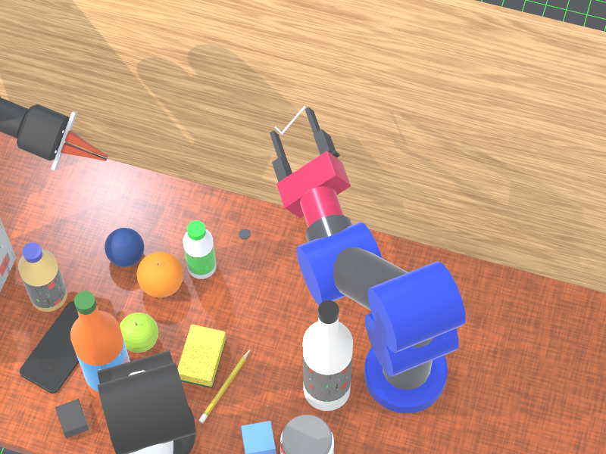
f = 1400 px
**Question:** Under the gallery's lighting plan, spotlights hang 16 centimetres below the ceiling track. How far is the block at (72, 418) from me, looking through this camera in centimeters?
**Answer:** 222 centimetres

